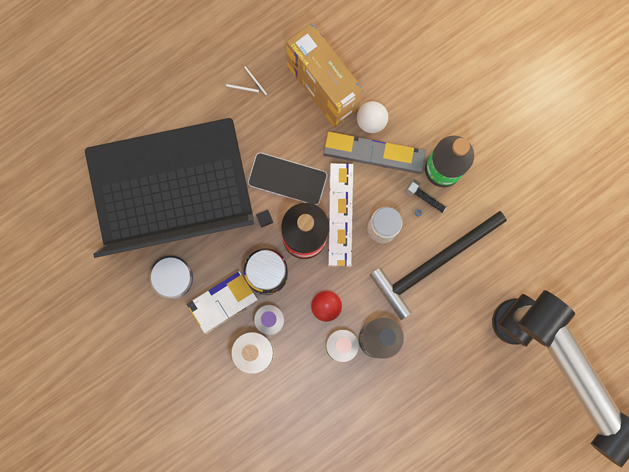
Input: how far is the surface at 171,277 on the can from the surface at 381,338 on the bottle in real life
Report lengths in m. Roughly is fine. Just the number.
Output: 0.5
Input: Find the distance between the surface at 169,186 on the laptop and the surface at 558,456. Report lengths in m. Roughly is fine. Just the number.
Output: 0.9
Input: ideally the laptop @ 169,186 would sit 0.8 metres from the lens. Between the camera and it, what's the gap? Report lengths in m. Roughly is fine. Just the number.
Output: 2.8
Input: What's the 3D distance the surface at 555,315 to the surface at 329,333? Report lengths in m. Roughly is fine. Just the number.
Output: 0.5
